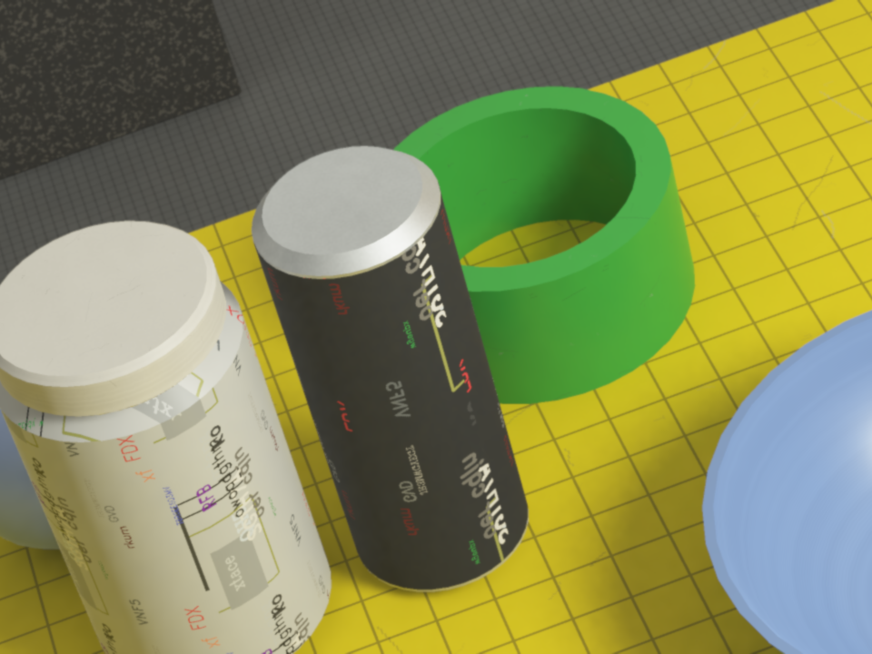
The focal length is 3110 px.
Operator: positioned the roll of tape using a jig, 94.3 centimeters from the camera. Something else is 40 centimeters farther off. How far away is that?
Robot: 134.3 centimeters
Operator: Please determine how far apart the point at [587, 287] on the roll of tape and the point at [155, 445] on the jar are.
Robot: 16.7 centimeters
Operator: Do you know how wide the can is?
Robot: 5.2 centimeters
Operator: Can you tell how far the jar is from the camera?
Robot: 83.8 centimeters
